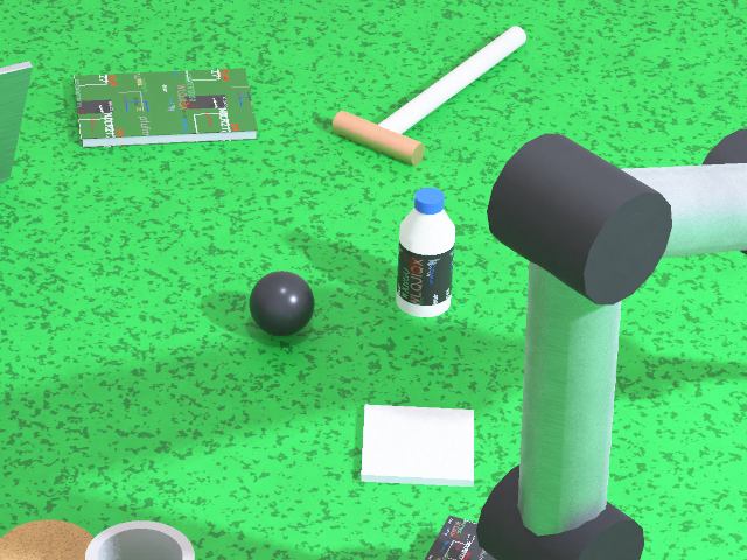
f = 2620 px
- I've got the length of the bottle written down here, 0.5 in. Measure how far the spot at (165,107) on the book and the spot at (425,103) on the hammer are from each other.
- 1 ft.
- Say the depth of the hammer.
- 9.9 ft.
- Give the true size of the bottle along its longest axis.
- 0.5 in can't be right. It looks like about 0.5 ft.
